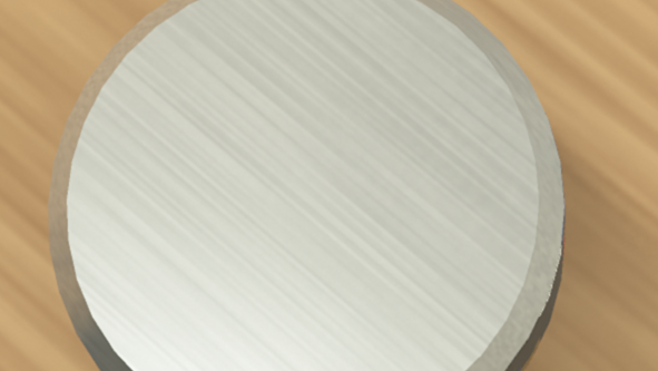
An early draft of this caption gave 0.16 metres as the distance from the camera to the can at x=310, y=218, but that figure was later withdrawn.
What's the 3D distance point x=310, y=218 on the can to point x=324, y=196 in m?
Around 0.004 metres, point to point.
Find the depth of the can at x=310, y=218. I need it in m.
About 0.402 metres.
